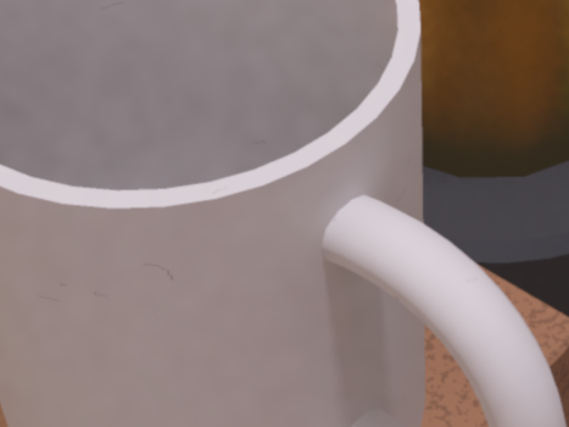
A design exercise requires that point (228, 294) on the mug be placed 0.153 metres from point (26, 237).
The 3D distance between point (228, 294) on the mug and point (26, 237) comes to 0.026 metres.
